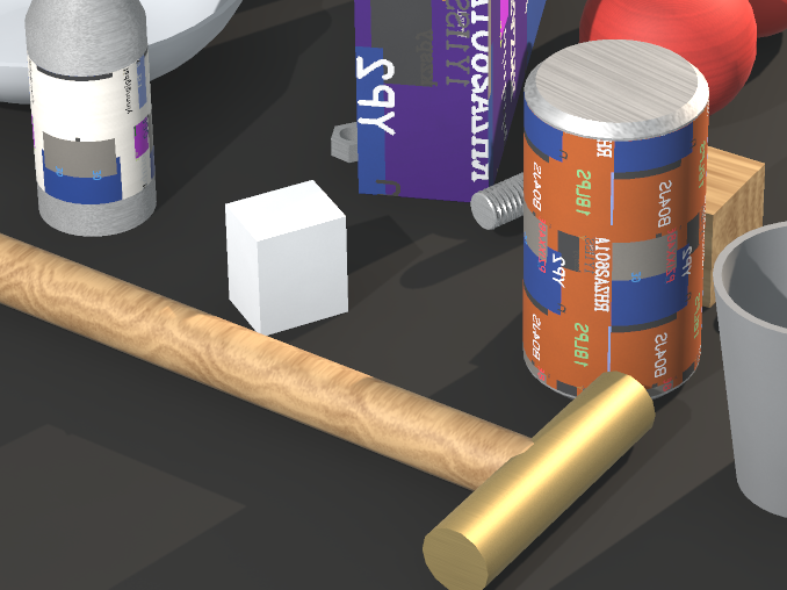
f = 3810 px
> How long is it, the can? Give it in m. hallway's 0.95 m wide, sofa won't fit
Roughly 0.12 m.
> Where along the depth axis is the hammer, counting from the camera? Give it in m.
The hammer sits about 1.37 m away.
